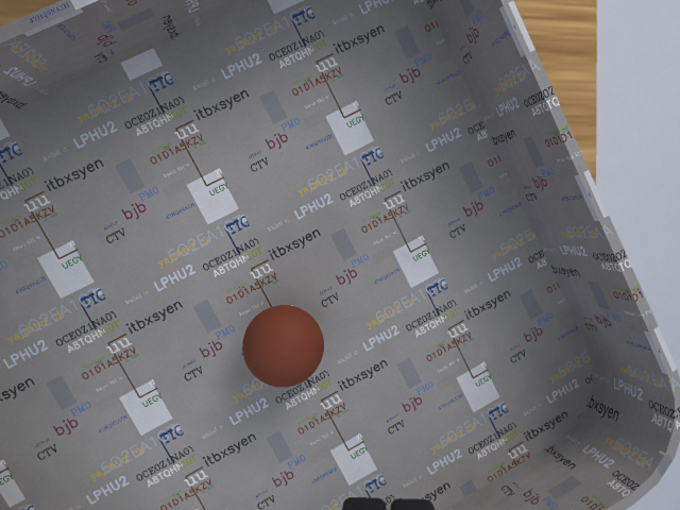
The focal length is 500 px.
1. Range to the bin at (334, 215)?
247 millimetres
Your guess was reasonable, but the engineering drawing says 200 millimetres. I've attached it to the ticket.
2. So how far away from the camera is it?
200 millimetres
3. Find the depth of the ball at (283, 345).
170 millimetres
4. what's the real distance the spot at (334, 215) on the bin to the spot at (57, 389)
122 millimetres
